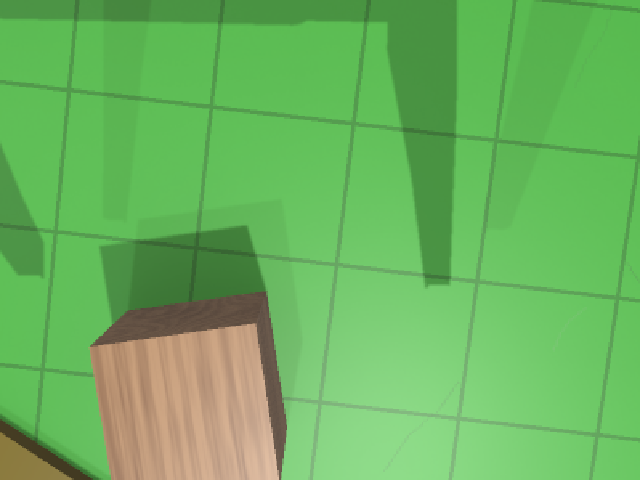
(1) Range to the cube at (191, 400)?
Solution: Relative to the camera, the cube at (191, 400) sits at a depth of 17.8 cm.
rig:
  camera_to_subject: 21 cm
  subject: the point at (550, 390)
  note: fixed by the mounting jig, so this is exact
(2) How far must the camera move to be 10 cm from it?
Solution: It works out to 11 cm.
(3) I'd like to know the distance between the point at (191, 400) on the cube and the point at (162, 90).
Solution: The point at (191, 400) on the cube and the point at (162, 90) are 7.5 cm apart.
